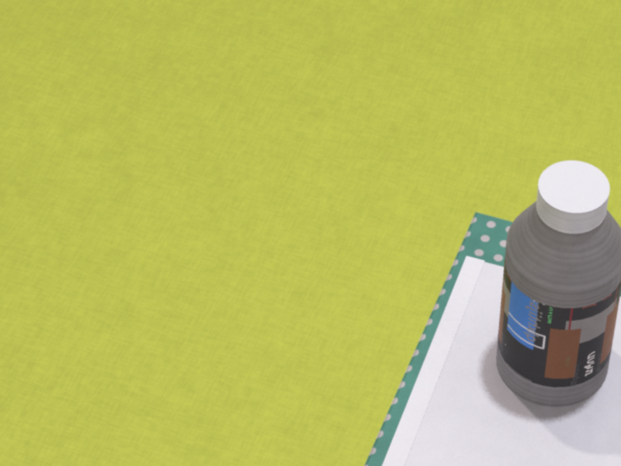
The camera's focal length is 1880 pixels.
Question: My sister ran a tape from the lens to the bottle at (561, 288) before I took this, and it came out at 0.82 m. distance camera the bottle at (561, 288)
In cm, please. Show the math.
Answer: Distance ≈ 82.0 cm (given)
There's nothing to calculate: the depth is 82.0 cm.
